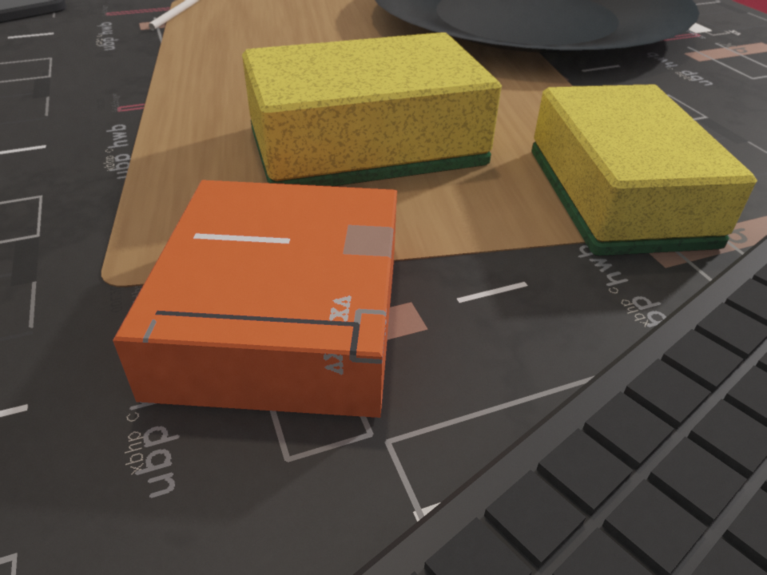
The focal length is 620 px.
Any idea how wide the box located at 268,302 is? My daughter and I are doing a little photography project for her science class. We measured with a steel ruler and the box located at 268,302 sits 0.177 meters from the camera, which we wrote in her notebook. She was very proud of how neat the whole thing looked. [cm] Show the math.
Distance from the camera ≈ 17.7 cm, as given
Opposite edges: (142, 288), (389, 303)
Apparent size = √((389 - 142)² + (303 - 288)²) = 247 px
Actual size = distance from the camera · apparent size / focal length = 17.7 · 247 / 620 = 7.1 cm
